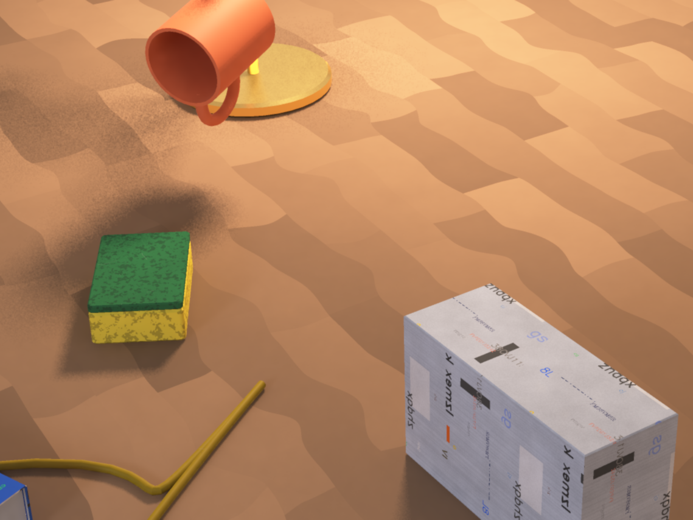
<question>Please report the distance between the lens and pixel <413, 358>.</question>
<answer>93 centimeters</answer>
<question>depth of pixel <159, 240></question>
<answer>115.3 centimeters</answer>
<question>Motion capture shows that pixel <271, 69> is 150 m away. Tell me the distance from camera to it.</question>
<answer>About 146.2 centimeters, going by the photo. Is 150 m a typo?</answer>
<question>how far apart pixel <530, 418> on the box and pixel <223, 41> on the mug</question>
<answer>48.2 centimeters</answer>
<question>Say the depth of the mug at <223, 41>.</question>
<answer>120.1 centimeters</answer>
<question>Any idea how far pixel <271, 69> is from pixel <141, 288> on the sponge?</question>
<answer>42.2 centimeters</answer>
